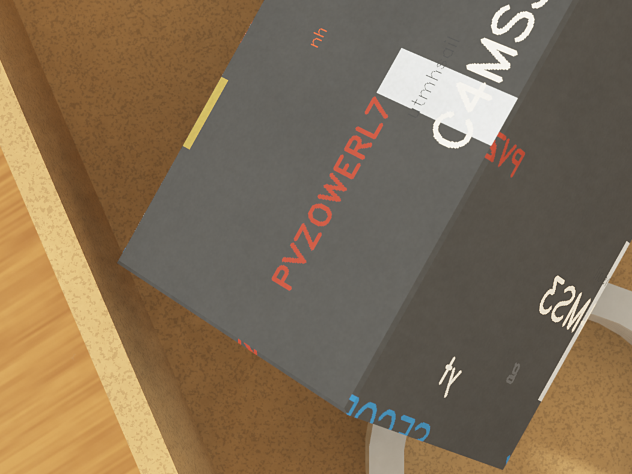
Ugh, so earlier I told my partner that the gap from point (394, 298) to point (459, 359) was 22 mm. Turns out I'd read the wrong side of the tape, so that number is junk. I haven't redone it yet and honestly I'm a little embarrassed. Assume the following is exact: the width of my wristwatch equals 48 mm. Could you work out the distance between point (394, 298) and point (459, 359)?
around 29 mm

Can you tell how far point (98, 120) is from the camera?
around 368 mm

